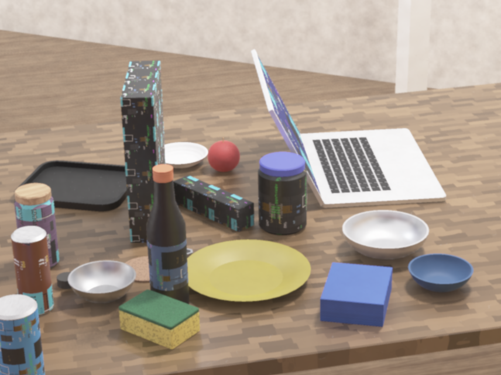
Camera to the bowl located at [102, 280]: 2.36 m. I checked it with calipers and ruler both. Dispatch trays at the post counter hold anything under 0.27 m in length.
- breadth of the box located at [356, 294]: 0.12 m
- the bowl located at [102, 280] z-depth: 2.36 m
